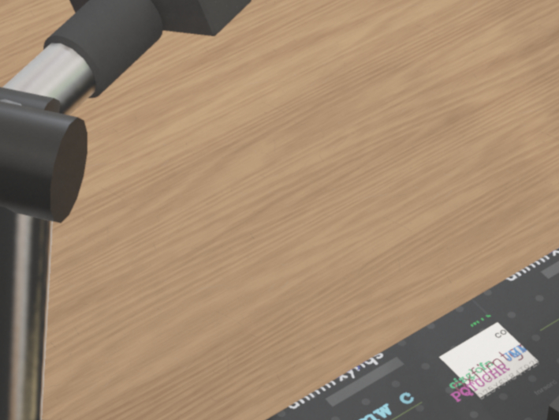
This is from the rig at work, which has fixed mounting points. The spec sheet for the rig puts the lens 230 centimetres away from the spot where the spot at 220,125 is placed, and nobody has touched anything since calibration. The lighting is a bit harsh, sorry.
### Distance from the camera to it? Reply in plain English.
230 centimetres from the camera.

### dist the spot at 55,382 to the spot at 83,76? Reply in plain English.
I get 96.4 centimetres.

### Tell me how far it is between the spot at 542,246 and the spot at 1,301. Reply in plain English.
131.8 centimetres

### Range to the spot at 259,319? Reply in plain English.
The depth is 211.2 centimetres.

